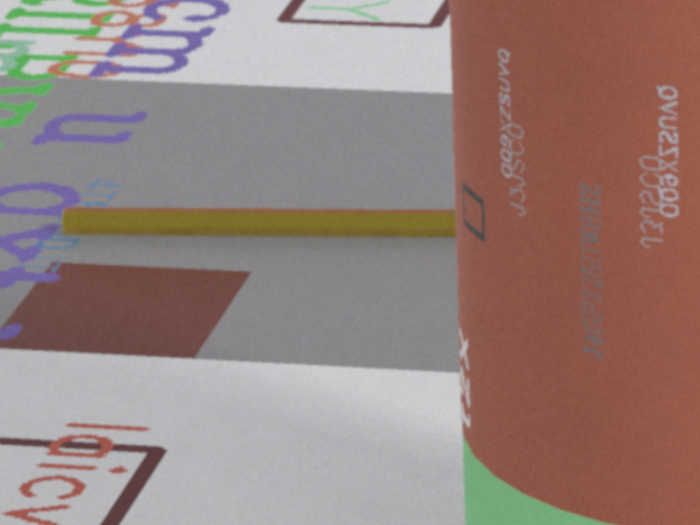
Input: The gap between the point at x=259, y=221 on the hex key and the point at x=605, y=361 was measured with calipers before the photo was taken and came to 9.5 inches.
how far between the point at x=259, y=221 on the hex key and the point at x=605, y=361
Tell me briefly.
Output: Straight-line distance, the point at x=259, y=221 on the hex key to the point at x=605, y=361: 9.5 inches.
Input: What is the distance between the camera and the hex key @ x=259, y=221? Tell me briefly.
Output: The range from the camera to the hex key @ x=259, y=221 is 32.4 inches.
